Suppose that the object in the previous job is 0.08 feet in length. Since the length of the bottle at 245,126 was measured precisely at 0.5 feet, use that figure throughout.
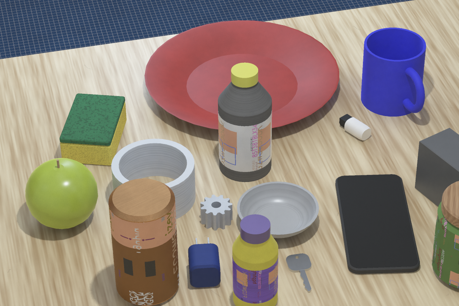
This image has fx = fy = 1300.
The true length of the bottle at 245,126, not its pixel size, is 0.5 feet.
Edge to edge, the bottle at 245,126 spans 0.2 feet.
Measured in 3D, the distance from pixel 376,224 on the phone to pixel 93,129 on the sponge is 1.2 feet.
